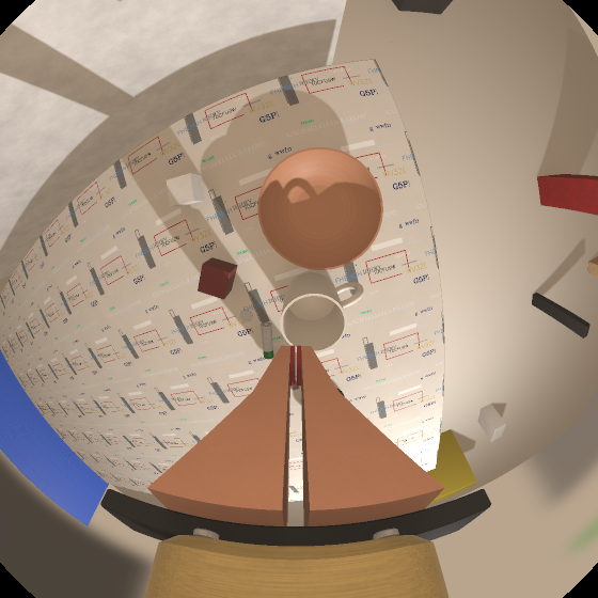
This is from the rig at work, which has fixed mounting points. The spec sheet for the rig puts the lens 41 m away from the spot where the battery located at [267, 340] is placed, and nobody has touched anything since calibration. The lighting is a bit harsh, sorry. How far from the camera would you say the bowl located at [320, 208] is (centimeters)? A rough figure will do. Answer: Approx. 35 cm.
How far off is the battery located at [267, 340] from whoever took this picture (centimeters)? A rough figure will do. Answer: About 41 cm, going by the photo. Is 41 m a typo?
